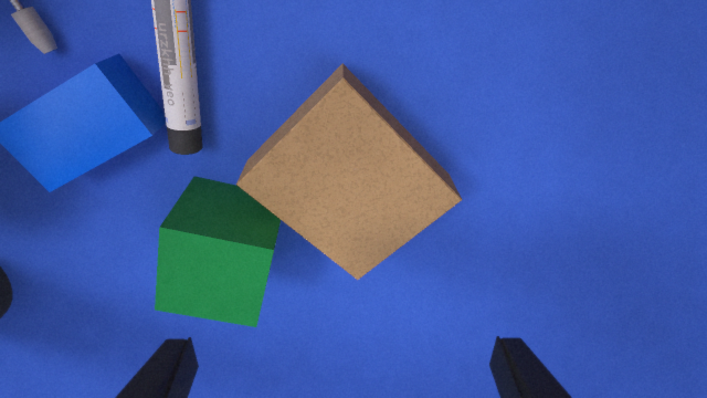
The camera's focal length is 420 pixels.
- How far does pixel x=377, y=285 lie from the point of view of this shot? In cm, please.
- 30.7 cm.
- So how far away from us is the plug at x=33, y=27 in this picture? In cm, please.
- 20.7 cm.
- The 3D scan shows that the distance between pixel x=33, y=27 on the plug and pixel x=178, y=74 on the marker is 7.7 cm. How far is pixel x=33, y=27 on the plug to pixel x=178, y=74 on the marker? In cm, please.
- 7.7 cm.
